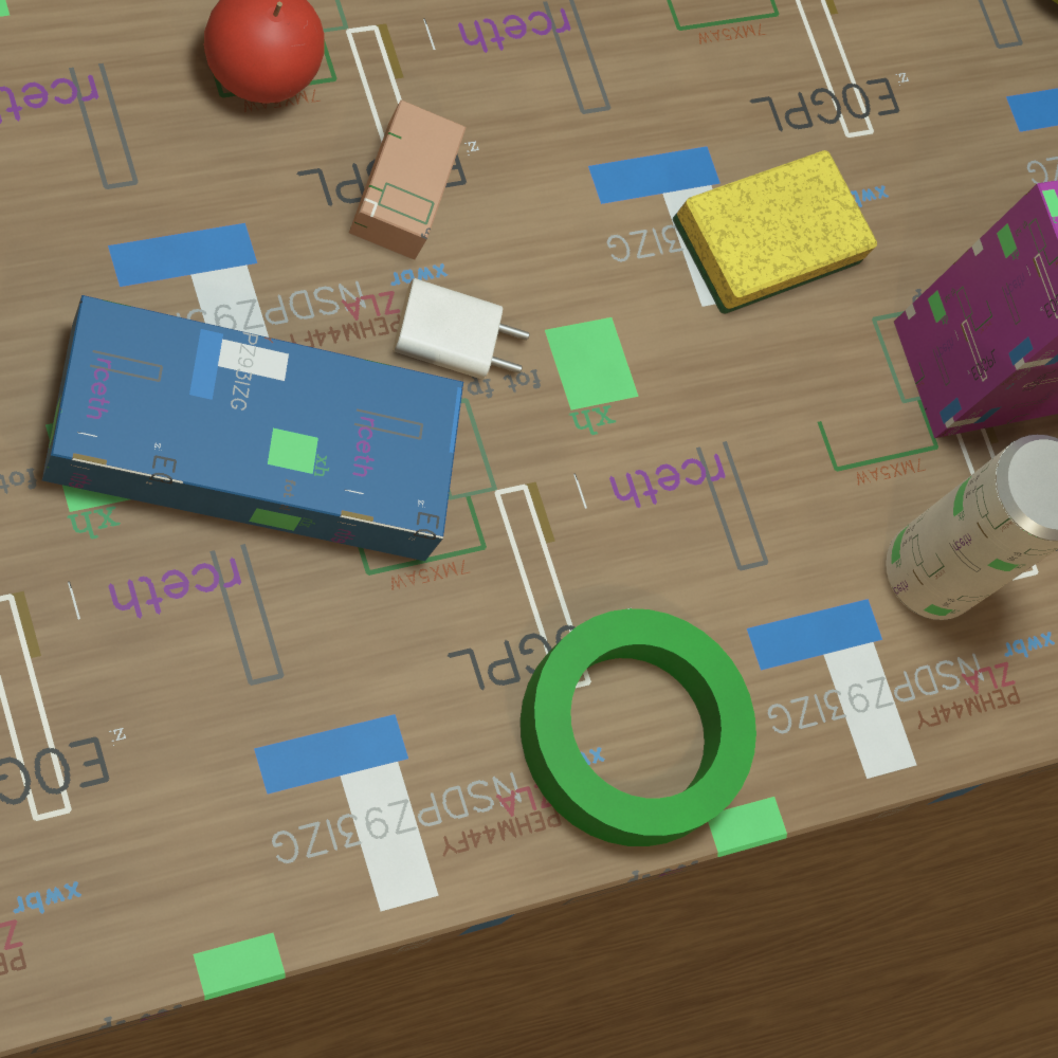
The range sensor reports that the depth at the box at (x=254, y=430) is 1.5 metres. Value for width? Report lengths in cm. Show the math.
Depth = 150.0 cm, as given
Endpoints: (238, 521), (276, 339)
Size in the image = √((276 - 238)² + (521 - 339)²) = 186 px
Focal length ≈ 2600 px
Physical size = depth × size in the image / focal length = 150.0 × 186 / 2600 = 10.7 cm
